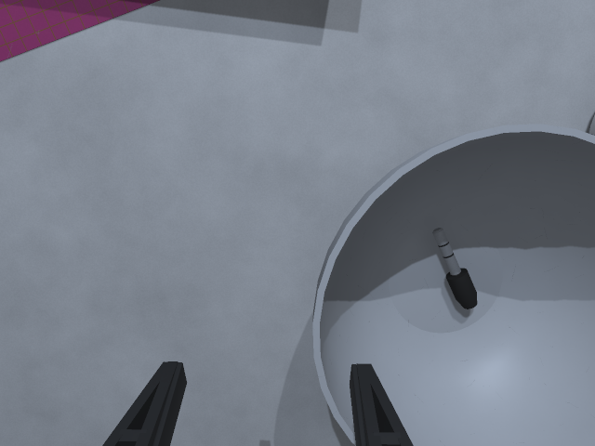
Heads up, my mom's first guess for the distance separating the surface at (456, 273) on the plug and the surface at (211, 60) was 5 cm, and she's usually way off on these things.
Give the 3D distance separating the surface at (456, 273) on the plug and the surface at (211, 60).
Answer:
18.3 cm
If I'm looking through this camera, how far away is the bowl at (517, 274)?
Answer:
25.5 cm
